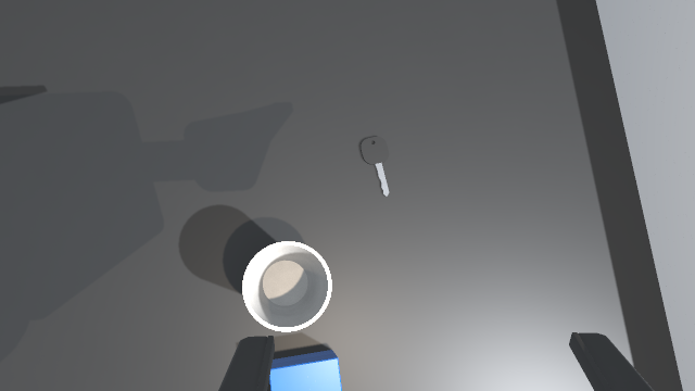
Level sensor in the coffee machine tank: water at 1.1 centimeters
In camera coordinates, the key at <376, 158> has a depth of 47 centimeters.
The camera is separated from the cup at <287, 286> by 44 centimeters.
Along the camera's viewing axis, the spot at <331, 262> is 45 centimeters out.
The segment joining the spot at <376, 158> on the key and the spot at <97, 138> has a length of 26 centimeters.
